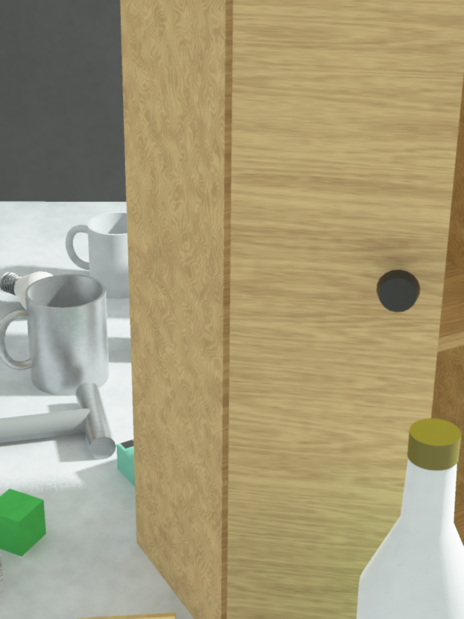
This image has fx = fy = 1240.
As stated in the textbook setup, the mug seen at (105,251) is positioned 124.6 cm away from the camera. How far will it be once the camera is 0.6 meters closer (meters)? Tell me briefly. Going by the figure you gave, it's 0.646 meters.
